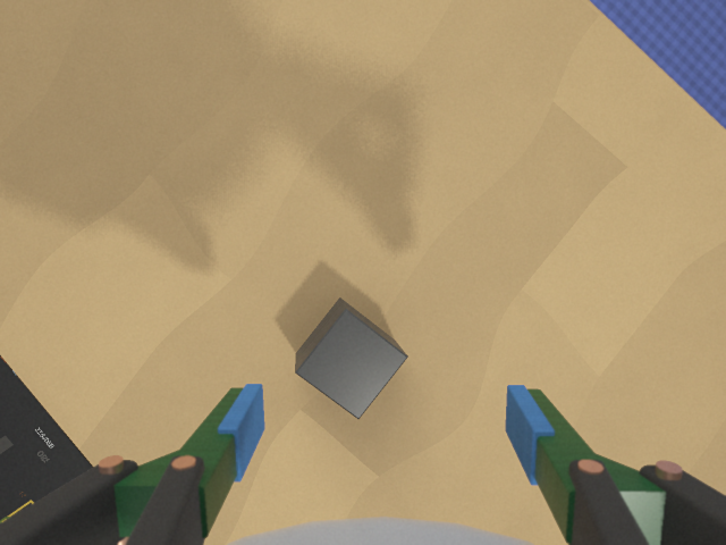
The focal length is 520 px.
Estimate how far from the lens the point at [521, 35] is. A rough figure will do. 0.22 metres
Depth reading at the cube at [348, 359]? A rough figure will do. 0.2 metres
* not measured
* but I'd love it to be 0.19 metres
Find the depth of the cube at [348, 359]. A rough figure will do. 0.2 metres
